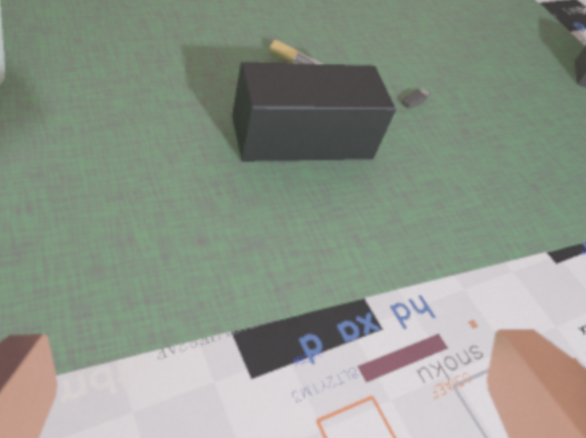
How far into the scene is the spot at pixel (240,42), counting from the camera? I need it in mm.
around 430 mm
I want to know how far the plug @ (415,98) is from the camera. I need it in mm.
around 421 mm
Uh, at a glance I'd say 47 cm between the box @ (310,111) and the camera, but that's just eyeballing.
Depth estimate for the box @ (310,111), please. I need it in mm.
around 328 mm
